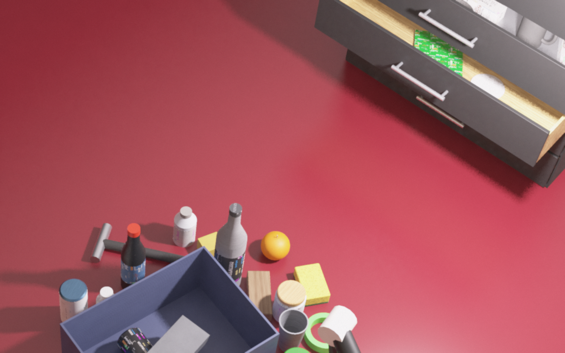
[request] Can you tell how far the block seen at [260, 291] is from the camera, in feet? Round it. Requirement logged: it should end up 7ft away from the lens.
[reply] About 9ft
